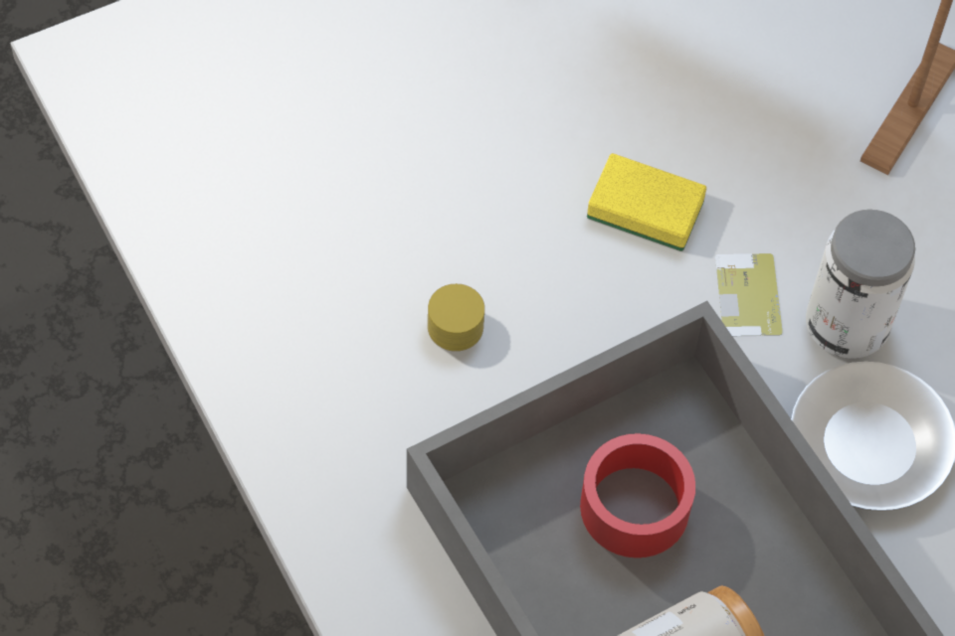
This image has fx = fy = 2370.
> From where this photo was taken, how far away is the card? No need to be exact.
I'd estimate 2.2 metres.
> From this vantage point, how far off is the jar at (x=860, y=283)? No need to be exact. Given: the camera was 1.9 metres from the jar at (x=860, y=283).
That's 1.9 metres.
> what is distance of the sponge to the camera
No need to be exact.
It's 2 metres away.
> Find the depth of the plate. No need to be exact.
The depth is 2 metres.
